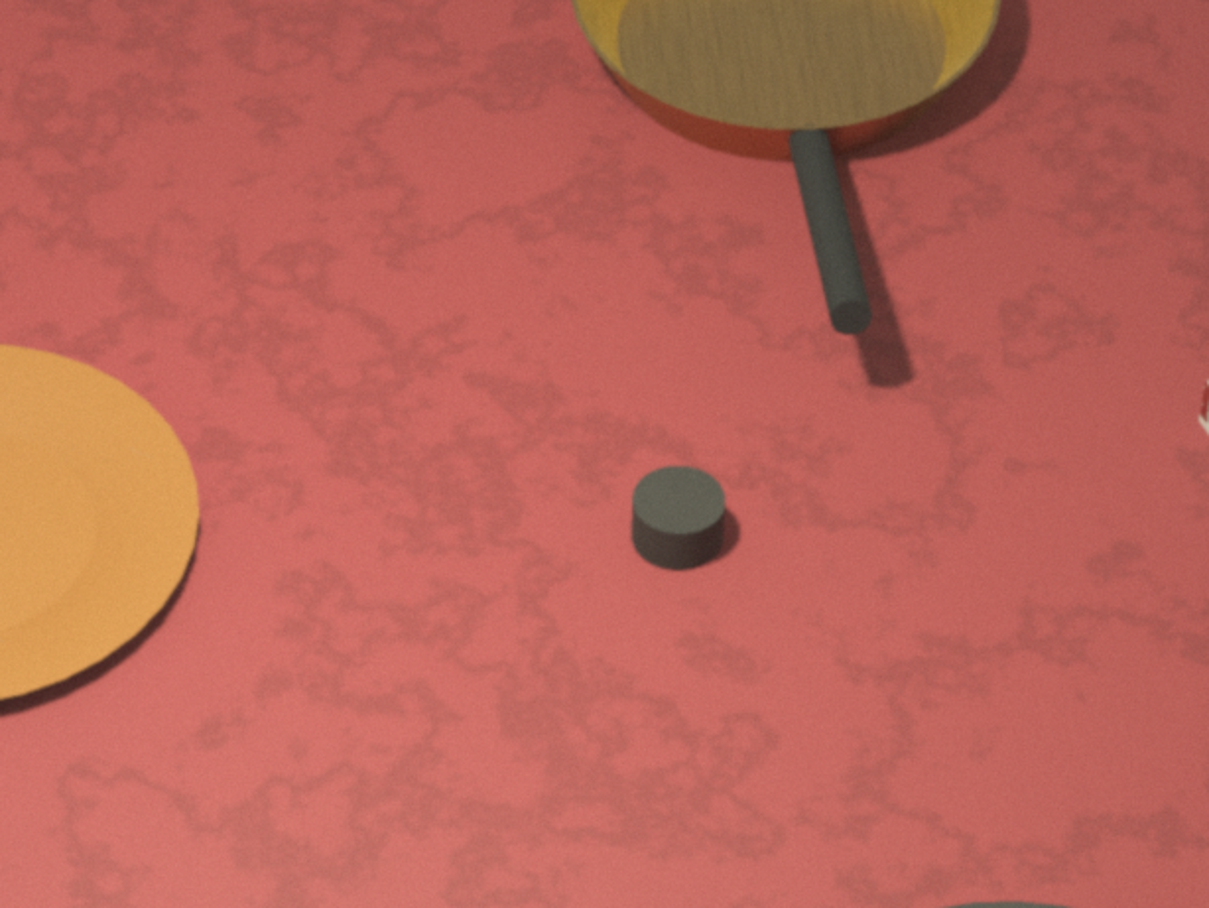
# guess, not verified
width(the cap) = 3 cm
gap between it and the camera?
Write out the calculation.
Physical span ≈ 4.5 cm
Edges: (633, 518), (723, 518)
Span in pixels = 723 - 633 = 90 px
Focal length ≈ 4190 px
Distance = focal length * physical span / span in pixels = 4190 * 4.5 / 90 = 209.5 cm
